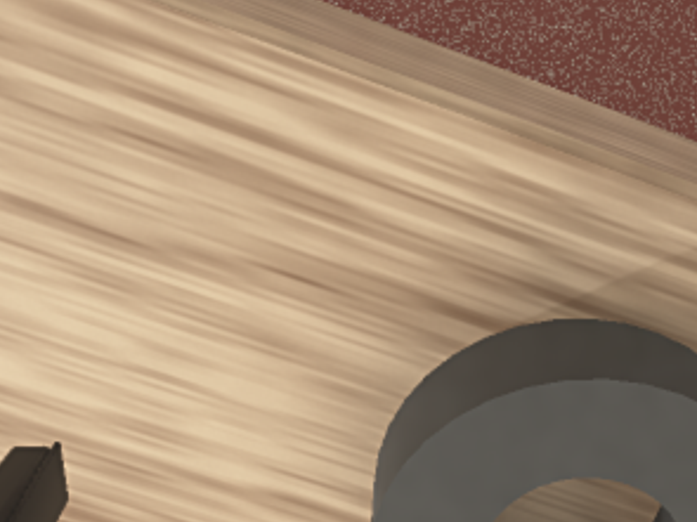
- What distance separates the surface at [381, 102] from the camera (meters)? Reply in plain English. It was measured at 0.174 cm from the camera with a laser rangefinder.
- I think there's been a mix-up: it looks like 0.174 m, not 0.174 cm.
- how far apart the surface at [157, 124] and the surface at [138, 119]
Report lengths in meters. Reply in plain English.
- Just about 0.003 m.
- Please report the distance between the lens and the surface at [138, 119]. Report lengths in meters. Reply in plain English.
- Approximately 0.178 m.
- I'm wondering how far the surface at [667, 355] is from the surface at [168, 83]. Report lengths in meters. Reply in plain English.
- 0.085 m or so.
